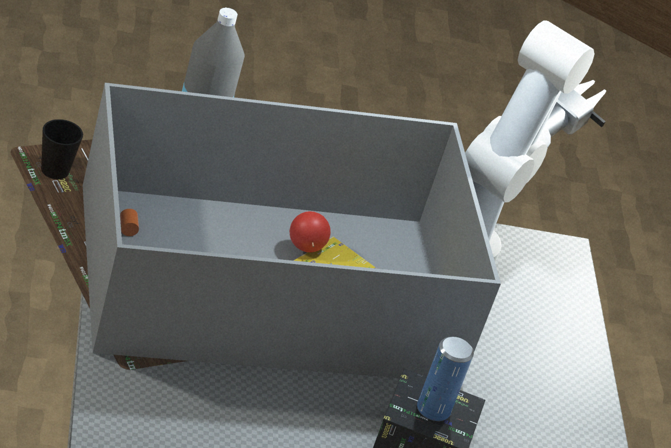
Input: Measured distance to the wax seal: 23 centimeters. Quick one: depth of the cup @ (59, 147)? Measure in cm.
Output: 348 centimeters.
